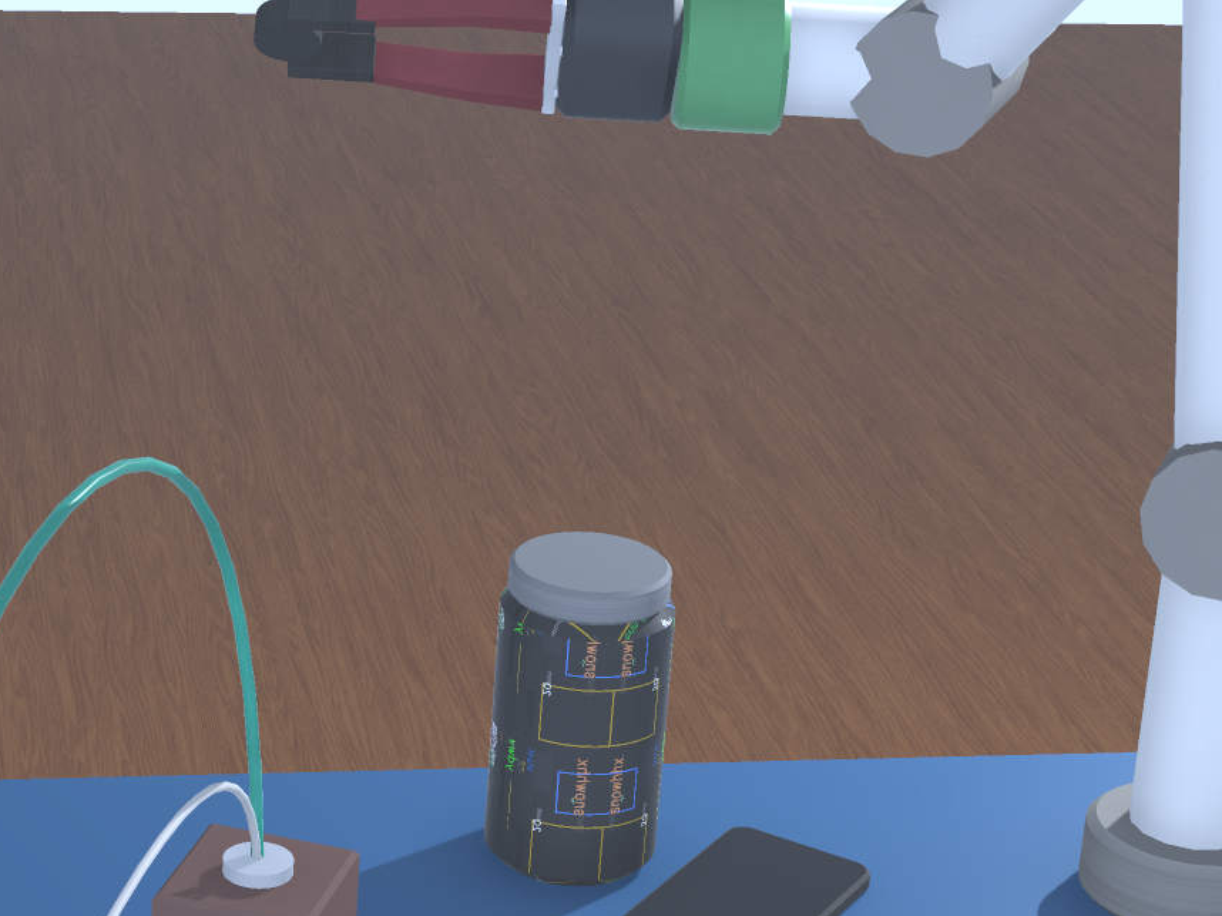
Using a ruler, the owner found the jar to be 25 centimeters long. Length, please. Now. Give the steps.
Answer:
Real span = 25.0 cm (your figure)
There's nothing to calculate: the length is 25.0 cm.
